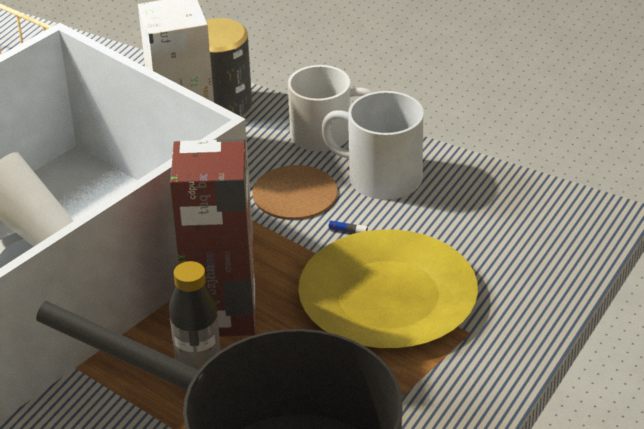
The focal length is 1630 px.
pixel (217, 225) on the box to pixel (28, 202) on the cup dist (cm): 23
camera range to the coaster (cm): 190
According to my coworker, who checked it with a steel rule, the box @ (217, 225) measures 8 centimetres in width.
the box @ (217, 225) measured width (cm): 8
